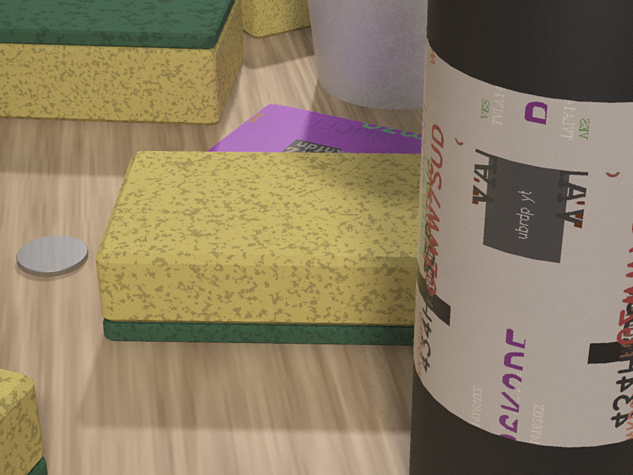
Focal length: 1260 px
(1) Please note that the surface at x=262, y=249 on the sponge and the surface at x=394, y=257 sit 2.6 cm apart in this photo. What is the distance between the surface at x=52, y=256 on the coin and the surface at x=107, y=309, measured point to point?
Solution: 3.7 cm.
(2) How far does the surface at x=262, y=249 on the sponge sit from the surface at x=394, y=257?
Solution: 2.6 cm.
